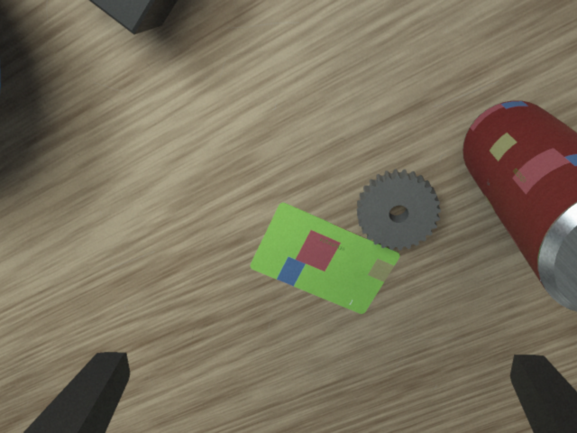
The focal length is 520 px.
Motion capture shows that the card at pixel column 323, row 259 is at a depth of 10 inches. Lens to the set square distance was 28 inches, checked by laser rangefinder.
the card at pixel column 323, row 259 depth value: 10 inches.
